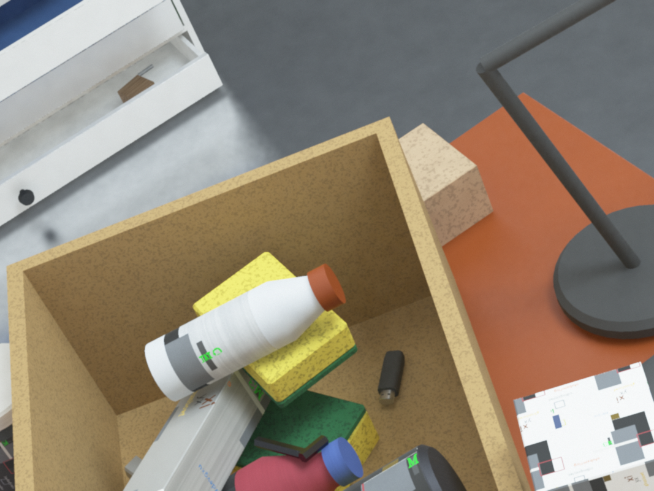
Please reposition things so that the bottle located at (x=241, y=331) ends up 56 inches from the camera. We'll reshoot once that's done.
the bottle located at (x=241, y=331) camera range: 43 inches
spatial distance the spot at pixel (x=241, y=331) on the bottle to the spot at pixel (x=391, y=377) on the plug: 6 inches
